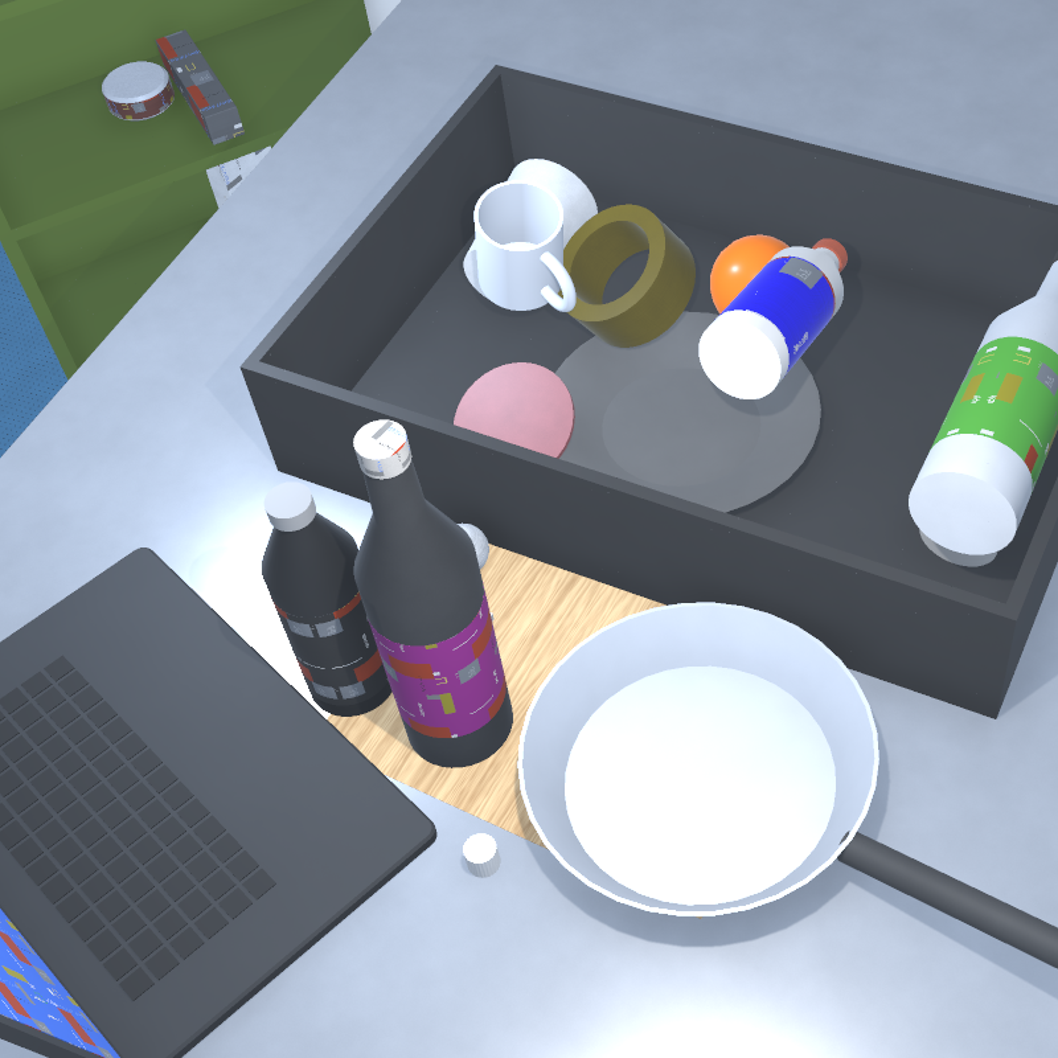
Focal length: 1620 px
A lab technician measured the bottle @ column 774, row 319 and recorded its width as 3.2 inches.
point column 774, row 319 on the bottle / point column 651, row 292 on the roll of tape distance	7.4 inches
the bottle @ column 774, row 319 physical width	3.2 inches
